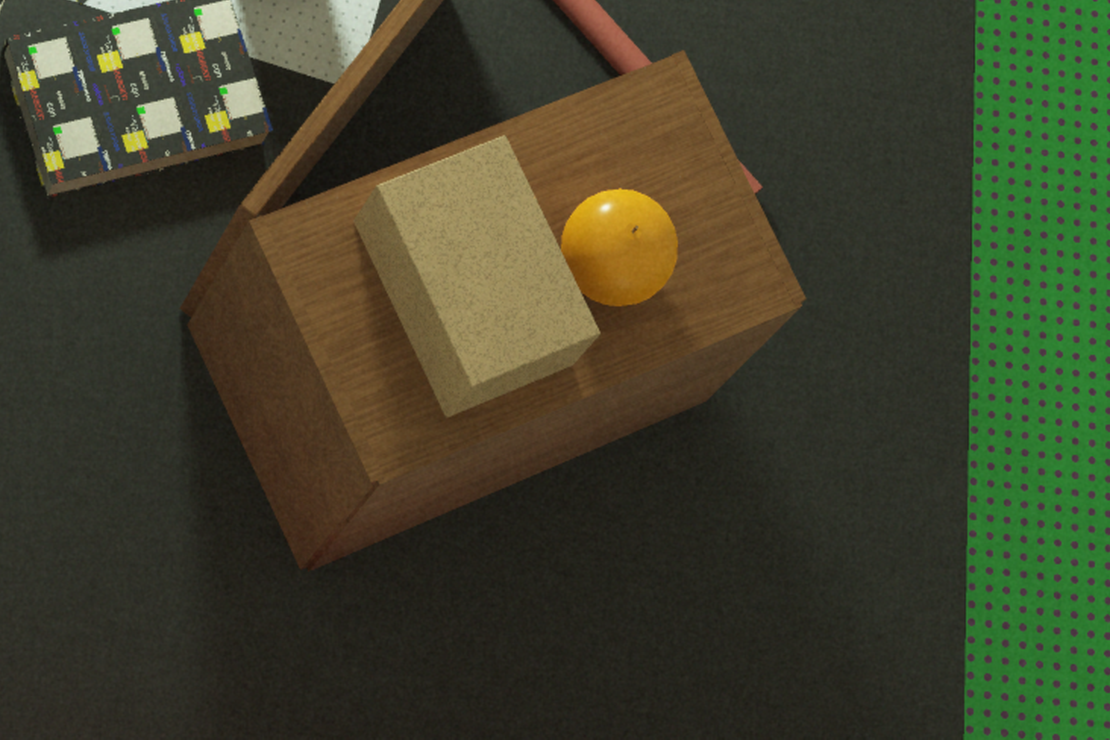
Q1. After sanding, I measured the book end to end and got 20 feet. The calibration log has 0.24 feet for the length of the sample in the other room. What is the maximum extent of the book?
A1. Roughly 0.6 feet. The 20 feet figure must have the wrong number or unit.

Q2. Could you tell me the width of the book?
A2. Around 0.4 feet

